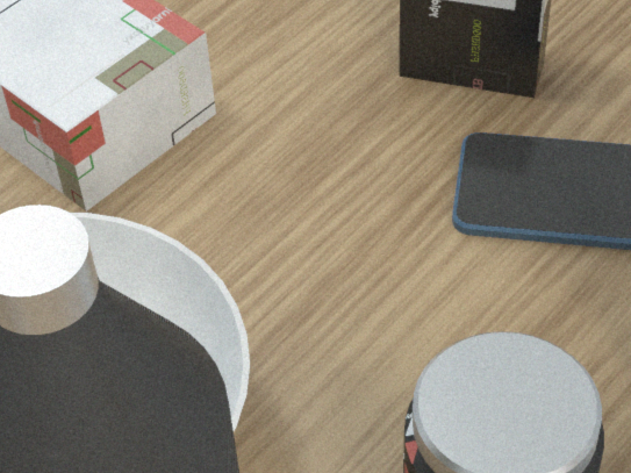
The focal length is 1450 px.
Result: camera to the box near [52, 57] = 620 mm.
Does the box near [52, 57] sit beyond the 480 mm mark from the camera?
Yes

